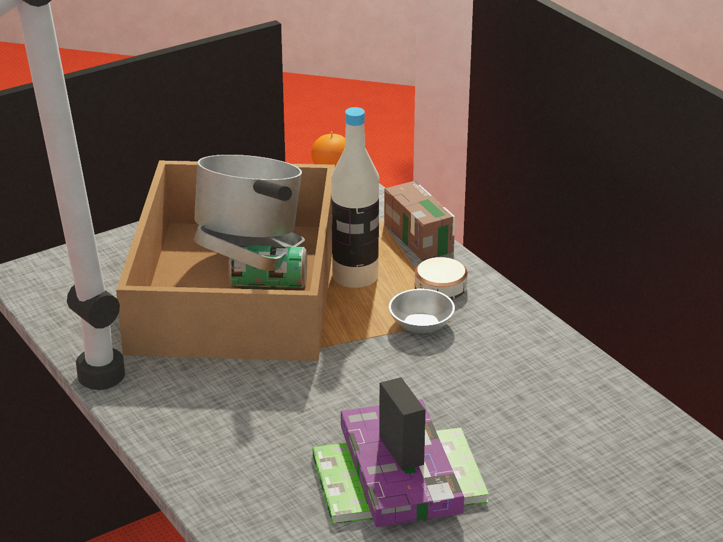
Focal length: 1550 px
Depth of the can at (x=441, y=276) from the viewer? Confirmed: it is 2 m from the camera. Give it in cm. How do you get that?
Distance ≈ 200.0 cm, as given
Answer: 200.0 cm
